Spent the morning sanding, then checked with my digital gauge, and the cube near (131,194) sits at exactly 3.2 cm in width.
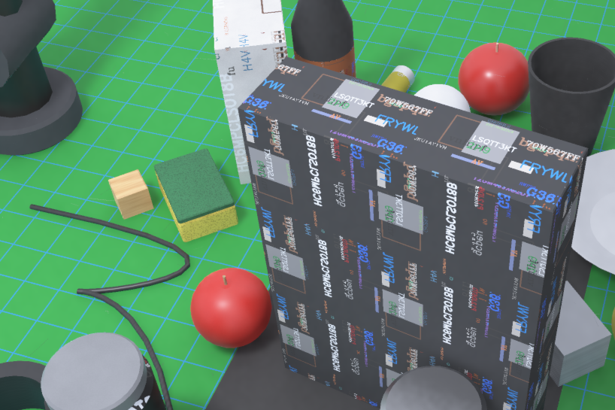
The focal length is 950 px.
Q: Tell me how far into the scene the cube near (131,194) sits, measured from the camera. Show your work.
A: Physical size ≈ 3.2 cm (from the question)
Endpoints: (115, 199), (147, 188)
Size in pixels = √((147 − 115)² + (199 − 188)²) = 34 px
Depth = focal length × physical size / size in pixels = 950 × 3.2 / 34 = 89.4 cm
